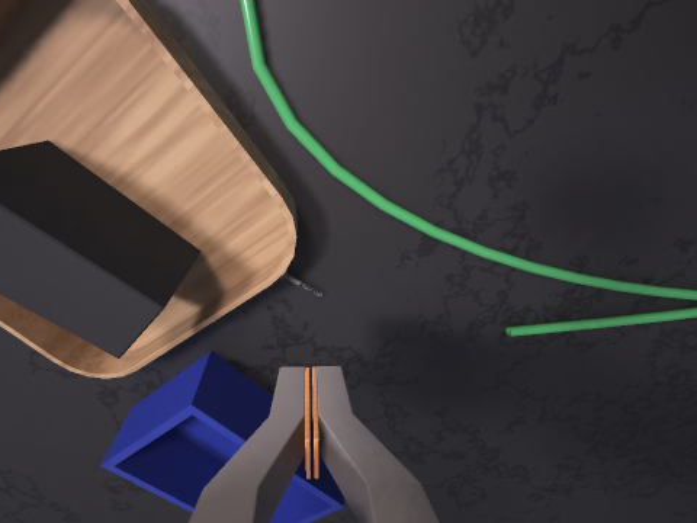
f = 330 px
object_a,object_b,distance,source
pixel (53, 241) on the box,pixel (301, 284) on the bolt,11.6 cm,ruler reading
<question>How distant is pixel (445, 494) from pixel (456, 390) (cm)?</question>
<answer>Going straight from pixel (456, 390) to pixel (445, 494) covers 14.1 cm.</answer>
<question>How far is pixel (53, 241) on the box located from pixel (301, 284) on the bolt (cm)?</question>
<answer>Pixel (53, 241) on the box and pixel (301, 284) on the bolt are 11.6 cm apart.</answer>
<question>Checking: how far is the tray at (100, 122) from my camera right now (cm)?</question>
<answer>The z-distance from the camera to the tray at (100, 122) is 14 cm.</answer>
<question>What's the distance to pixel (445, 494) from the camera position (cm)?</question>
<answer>Pixel (445, 494) sits 32.1 cm from the camera.</answer>
